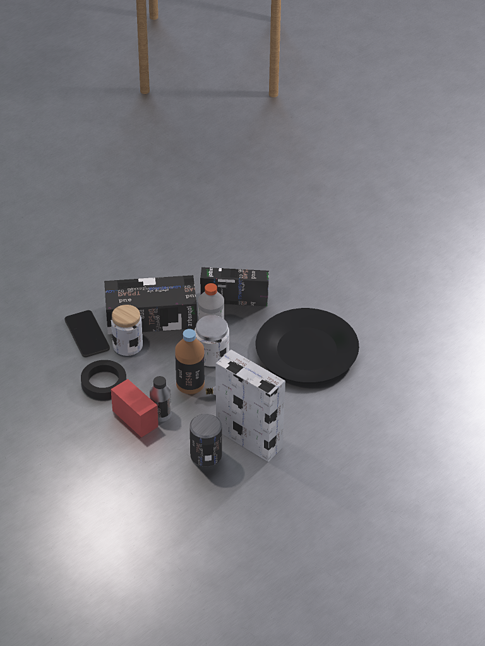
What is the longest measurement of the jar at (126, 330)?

0.13 m

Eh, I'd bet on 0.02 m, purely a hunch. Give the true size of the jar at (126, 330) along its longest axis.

0.13 m

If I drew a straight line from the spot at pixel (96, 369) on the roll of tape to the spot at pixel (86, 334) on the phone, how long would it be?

0.13 m

